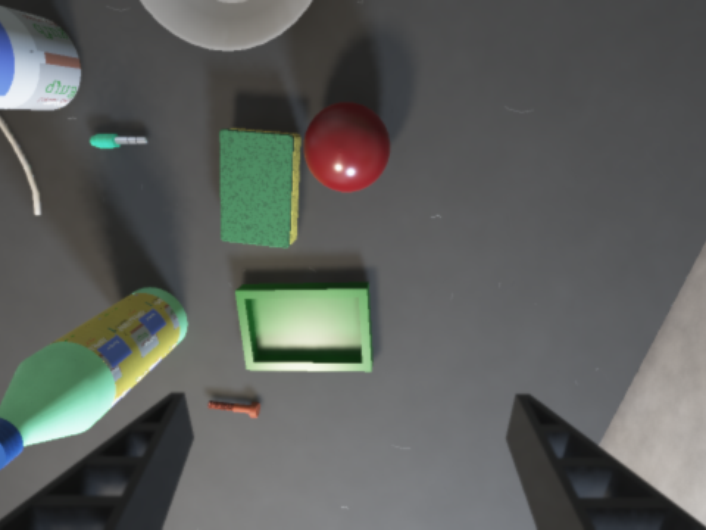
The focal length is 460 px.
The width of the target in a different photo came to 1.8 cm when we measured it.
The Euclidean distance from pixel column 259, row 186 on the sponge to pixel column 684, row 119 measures 33 cm.
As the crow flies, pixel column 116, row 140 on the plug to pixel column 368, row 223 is 23.2 cm.
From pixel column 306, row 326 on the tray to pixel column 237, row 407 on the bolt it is 11.7 cm.
